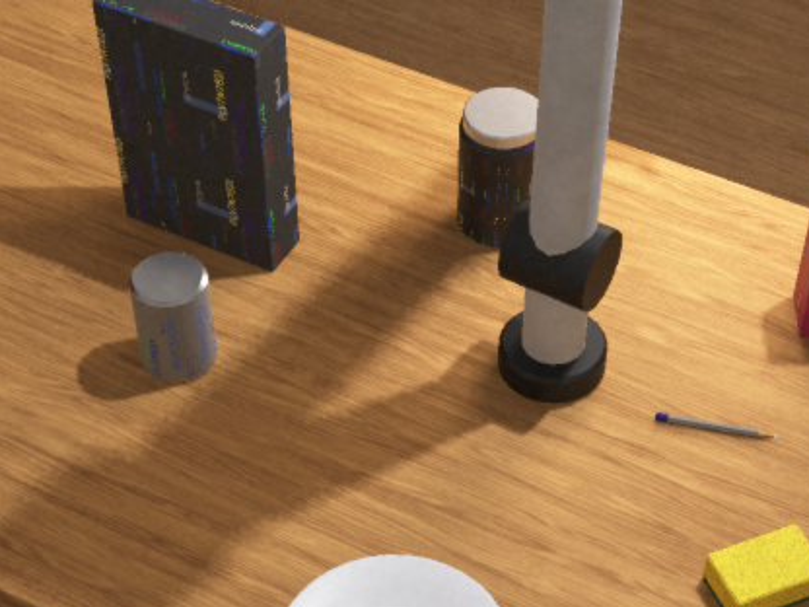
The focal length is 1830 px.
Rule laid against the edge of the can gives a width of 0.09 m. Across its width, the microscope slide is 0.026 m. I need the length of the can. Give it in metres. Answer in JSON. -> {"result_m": 0.15}
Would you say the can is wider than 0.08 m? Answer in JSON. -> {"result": true}
